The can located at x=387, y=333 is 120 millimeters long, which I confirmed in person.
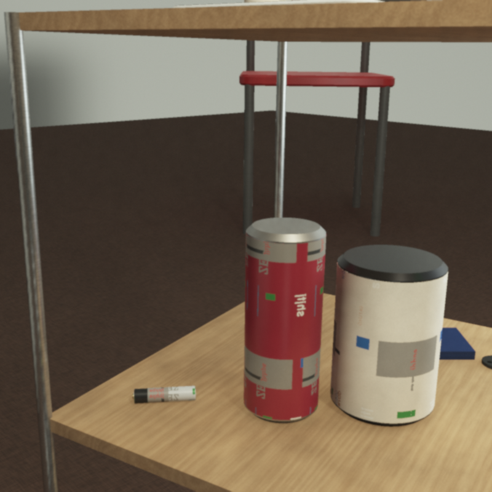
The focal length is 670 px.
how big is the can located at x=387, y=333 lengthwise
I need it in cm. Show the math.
Actual size = 12.0 cm (as stated)
There's nothing to calculate: the length is 12.0 cm.
